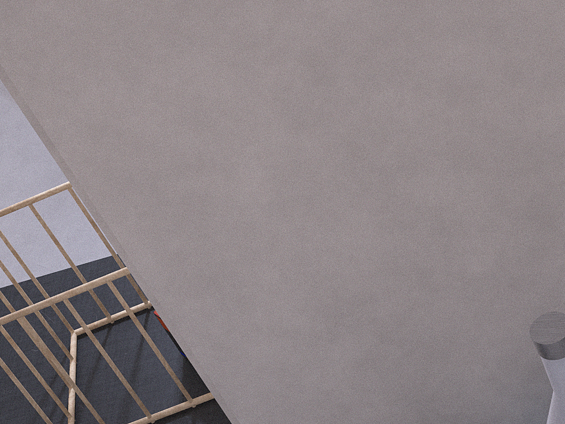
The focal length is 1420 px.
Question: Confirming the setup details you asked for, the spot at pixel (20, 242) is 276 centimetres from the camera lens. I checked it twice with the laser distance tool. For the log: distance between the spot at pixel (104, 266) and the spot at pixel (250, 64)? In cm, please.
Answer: 79 centimetres

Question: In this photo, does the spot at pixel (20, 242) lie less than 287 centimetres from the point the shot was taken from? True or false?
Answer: true

